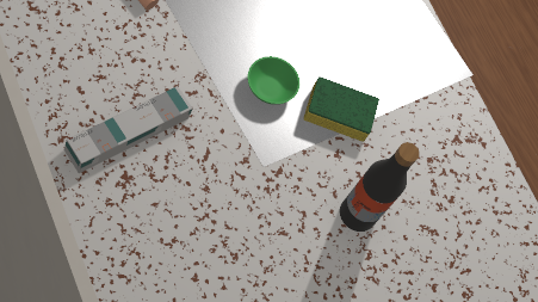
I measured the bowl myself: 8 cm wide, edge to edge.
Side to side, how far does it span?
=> 8 cm.
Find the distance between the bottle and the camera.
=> 175 cm.
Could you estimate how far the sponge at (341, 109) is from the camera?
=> 193 cm.
